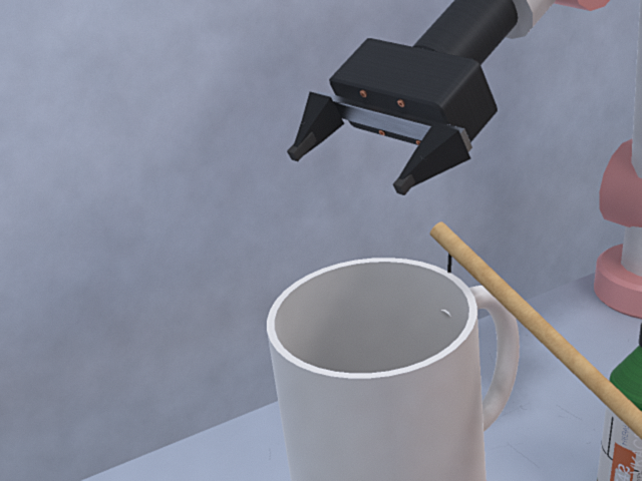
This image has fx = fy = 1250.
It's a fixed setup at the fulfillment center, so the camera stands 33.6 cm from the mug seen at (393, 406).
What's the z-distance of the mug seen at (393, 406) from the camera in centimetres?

33.6 cm.

